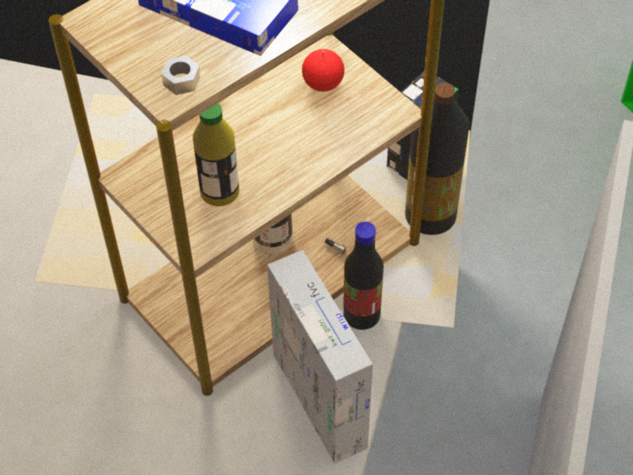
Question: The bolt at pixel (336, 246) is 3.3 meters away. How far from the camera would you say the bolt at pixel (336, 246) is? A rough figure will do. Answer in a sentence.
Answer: The camera is 3.3 meters from the bolt at pixel (336, 246).

